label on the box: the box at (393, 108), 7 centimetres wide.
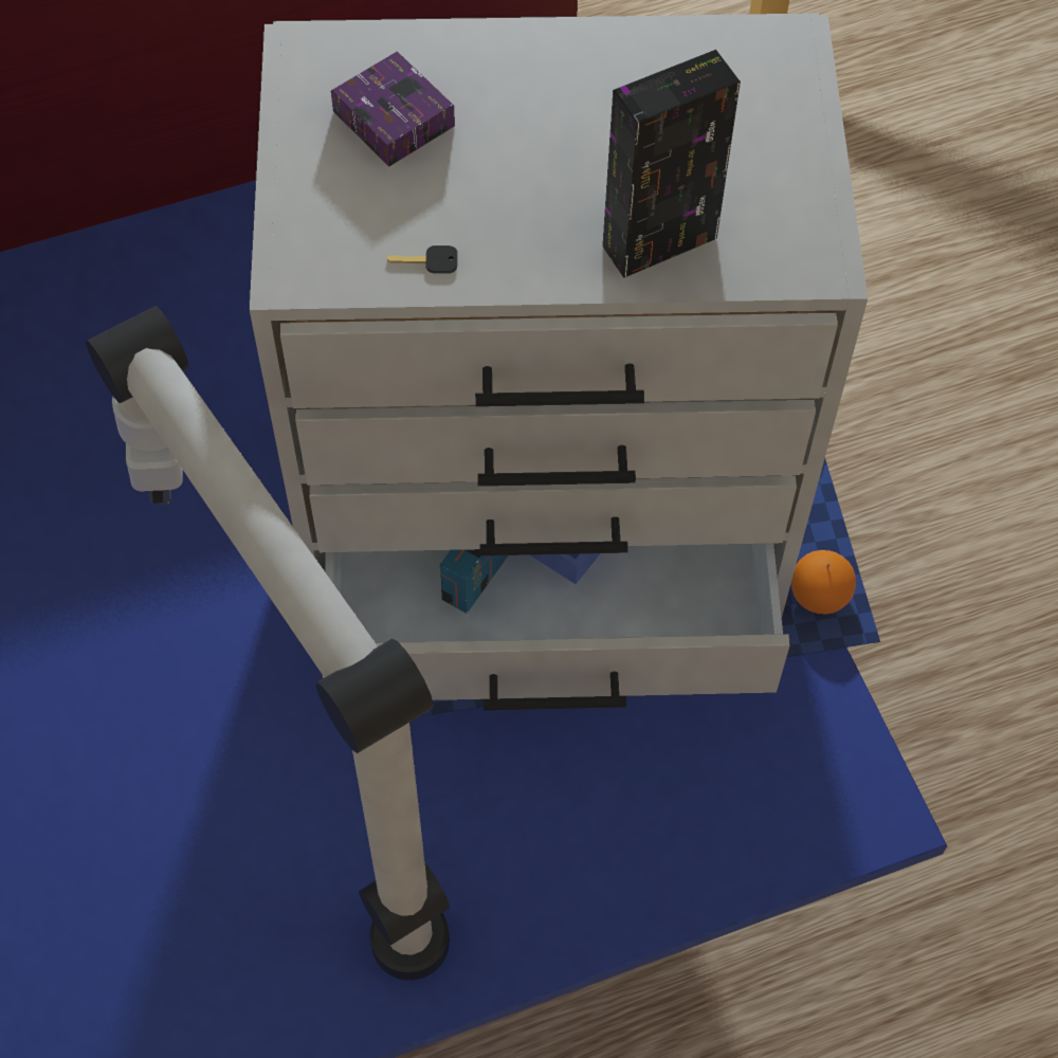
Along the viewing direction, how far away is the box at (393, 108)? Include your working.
Actual size: about 7.0 cm (from the question)
Edge pixels: (359, 74), (427, 142)
Size in the image = sqrt((427 - 359)^2 + (142 - 74)^2) = 96 px
Focal length: about 1920 px
Depth = focal length * actual size / size in the image = 1920 * 7.0 / 96 = 140.0 cm
